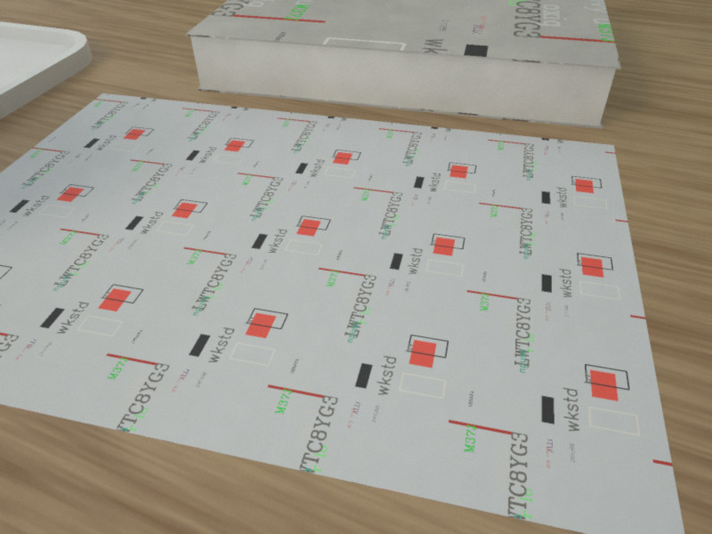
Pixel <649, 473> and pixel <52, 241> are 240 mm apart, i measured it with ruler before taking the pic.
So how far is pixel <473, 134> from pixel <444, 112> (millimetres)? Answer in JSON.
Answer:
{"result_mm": 28}
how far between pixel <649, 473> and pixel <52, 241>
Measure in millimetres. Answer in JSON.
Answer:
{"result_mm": 240}
